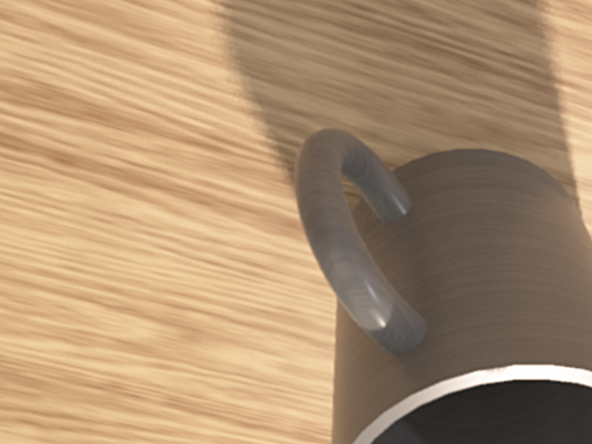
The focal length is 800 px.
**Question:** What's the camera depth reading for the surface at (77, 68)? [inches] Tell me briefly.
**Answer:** It's 8.7 in away.

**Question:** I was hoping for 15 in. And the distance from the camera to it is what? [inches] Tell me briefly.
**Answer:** Looks like 8.7 in.

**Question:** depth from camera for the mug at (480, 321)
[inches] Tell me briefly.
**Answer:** Its depth is about 6.1 in.

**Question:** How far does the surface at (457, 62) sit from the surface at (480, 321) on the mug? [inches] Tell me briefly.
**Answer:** Approximately 3.3 in.

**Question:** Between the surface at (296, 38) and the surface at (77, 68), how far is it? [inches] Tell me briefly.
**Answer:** About 2.3 in, straight-line.

